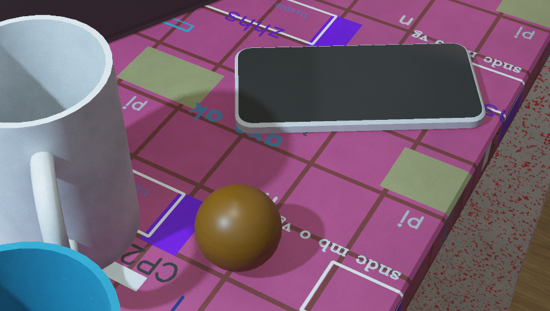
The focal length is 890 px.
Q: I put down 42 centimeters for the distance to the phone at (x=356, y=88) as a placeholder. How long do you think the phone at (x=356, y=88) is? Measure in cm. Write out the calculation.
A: Depth: about 52.4 cm
Opposite edges: (235, 91), (478, 85)
Apparent span = sqrt((478 - 235)^2 + (91 - 85)^2) = 243 px
Physical span = depth * apparent span / focal length = 52.4 * 243 / 890 = 14.3 cm
